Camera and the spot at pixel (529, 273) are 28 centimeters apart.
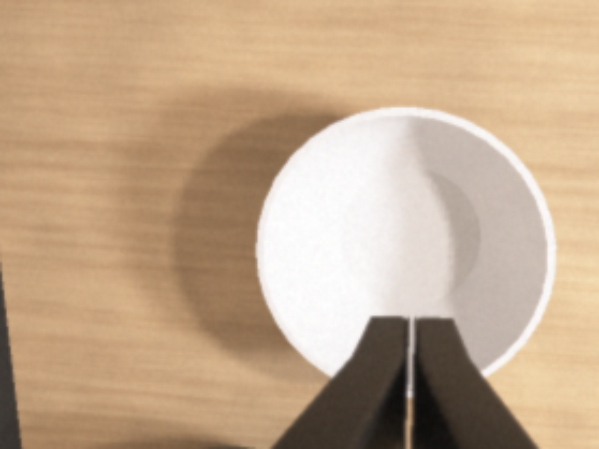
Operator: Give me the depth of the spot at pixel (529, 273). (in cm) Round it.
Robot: 28 centimeters.
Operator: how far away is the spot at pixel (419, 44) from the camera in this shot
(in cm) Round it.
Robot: 30 centimeters.
